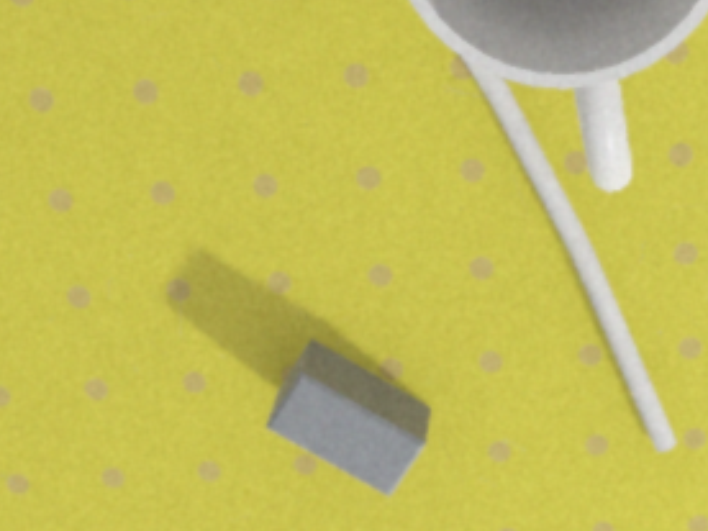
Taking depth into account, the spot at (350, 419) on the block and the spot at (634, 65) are 159 mm apart.
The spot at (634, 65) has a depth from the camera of 387 mm.
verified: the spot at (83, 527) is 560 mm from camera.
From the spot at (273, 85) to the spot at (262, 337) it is 76 mm.
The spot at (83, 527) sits 560 mm from the camera.
